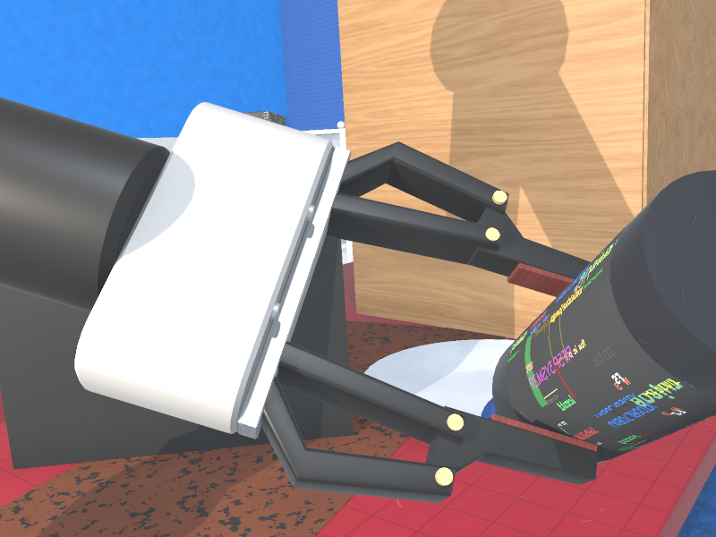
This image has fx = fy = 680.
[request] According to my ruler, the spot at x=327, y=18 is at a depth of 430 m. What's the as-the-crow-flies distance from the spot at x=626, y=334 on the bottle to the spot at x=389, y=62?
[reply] 85.6cm
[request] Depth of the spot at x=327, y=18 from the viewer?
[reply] That 430 m doesn't fit this picture. I'd estimate 429.9cm.
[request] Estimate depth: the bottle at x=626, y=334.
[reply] 15.2cm
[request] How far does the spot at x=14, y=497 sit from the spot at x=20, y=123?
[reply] 45.9cm
